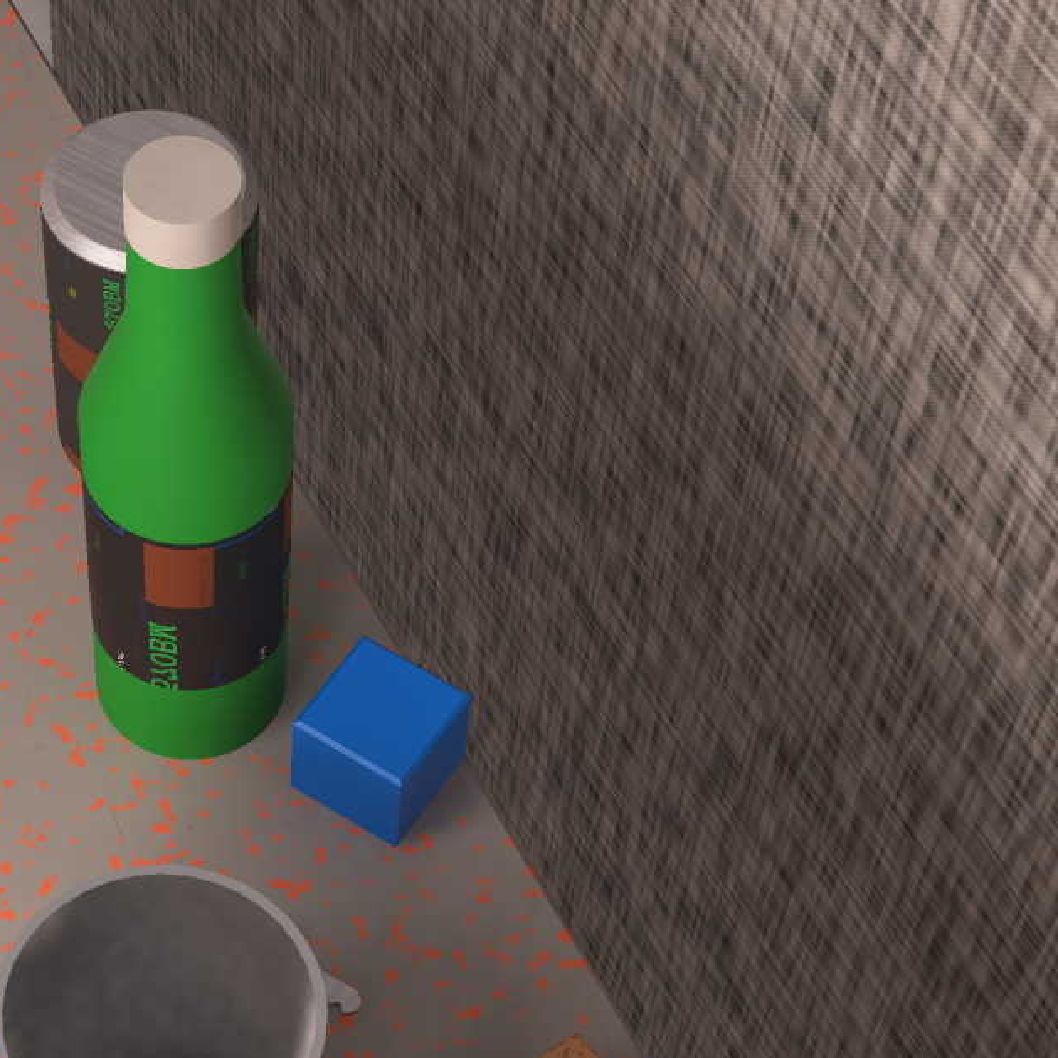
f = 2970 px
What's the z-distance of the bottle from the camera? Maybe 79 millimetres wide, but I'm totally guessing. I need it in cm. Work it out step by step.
Actual span ~ 5.8 cm
Edge pixels: (81, 448), (291, 448)
Span in the image = 291 - 81 = 210 px
Distance = focal length * actual span / span in the image = 2970 * 5.8 / 210 = 82.0 cm
